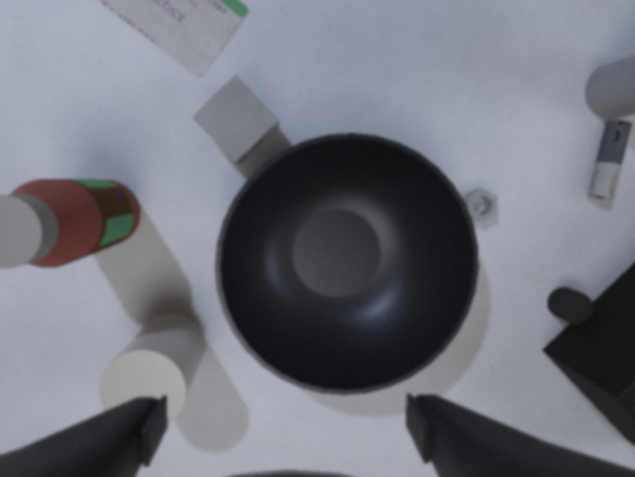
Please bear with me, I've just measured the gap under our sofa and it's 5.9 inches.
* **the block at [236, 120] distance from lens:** 9 inches
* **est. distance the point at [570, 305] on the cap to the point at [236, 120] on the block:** 10 inches
